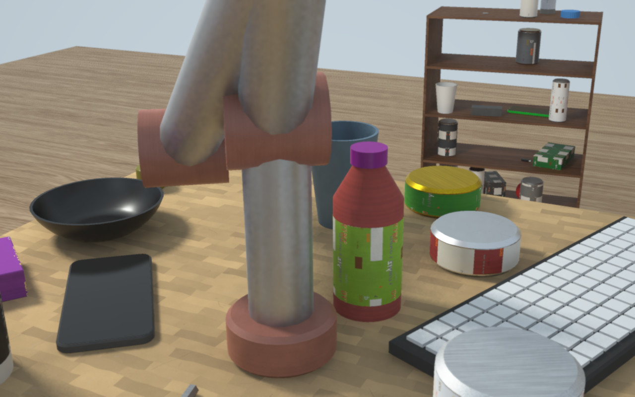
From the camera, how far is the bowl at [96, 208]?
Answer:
Roughly 85.9 cm.
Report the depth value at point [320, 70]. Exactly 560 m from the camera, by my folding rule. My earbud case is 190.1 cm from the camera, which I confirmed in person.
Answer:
About 561.1 cm, going by the photo. Is 560 m a typo?
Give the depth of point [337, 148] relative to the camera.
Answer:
Roughly 77.2 cm.
